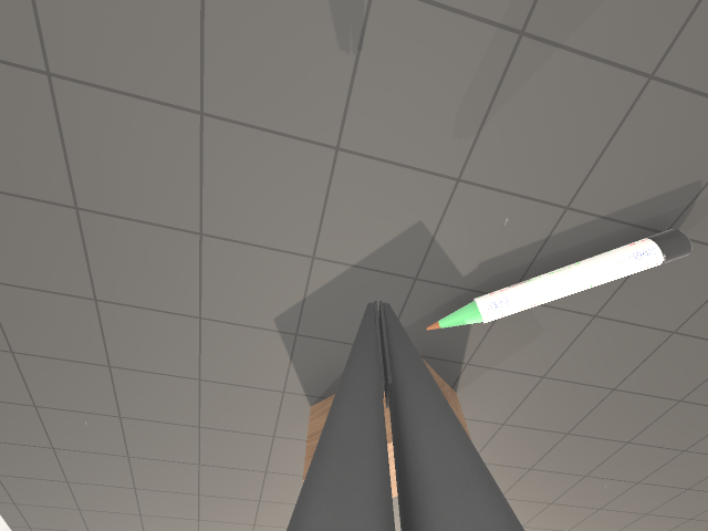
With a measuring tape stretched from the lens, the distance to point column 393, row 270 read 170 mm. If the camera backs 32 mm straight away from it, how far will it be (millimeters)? 202 mm
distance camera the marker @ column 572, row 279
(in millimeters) 160 mm
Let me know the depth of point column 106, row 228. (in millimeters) 155 mm
